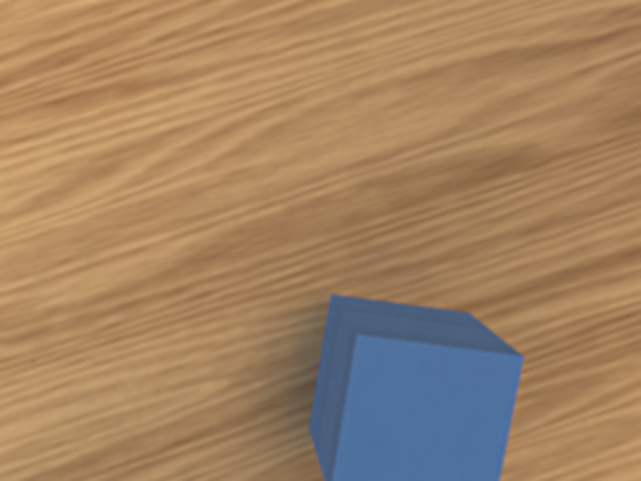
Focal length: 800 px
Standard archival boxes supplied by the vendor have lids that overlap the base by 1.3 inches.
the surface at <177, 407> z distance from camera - 9 inches
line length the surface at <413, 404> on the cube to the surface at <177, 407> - 3 inches
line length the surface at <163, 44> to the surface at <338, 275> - 3 inches
